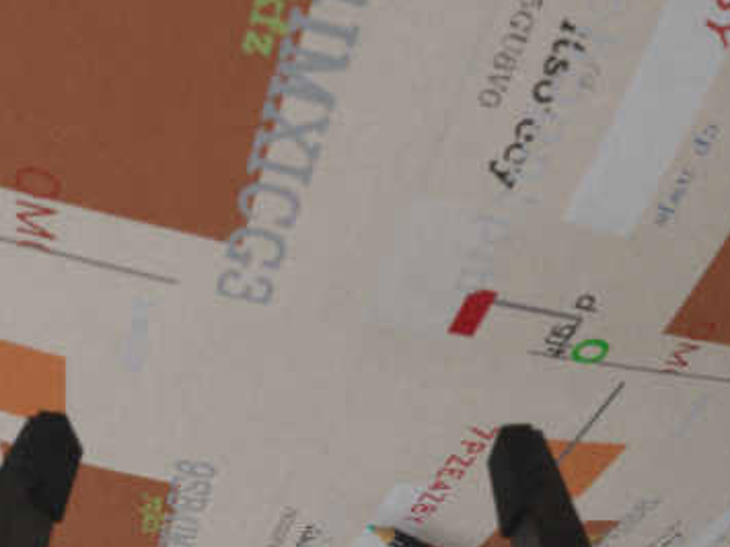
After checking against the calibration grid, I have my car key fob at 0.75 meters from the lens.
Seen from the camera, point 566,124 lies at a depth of 0.14 meters.
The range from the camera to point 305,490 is 0.22 meters.
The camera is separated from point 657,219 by 0.16 meters.
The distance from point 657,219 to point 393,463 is 0.12 meters.
